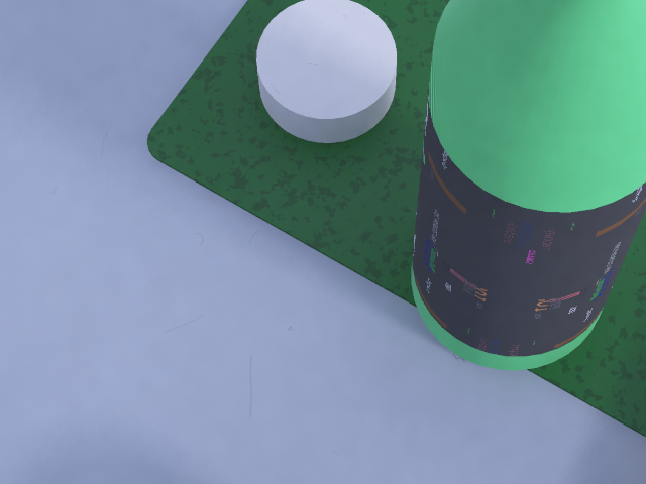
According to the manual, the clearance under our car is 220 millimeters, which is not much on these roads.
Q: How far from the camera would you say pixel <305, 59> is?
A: about 559 millimeters
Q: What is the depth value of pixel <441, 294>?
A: about 499 millimeters
